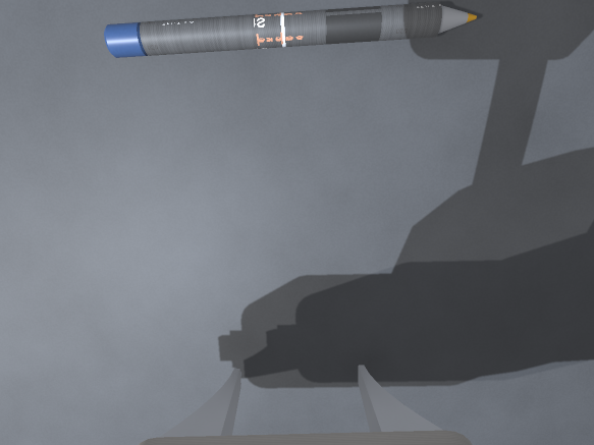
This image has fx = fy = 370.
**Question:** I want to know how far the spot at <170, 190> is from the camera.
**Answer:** Approximately 6 inches

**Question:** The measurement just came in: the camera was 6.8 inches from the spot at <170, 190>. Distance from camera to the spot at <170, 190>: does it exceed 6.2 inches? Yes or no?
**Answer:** Yes

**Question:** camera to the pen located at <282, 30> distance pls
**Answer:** Approximately 5.8 inches

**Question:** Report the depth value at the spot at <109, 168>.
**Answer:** Approximately 6.7 inches

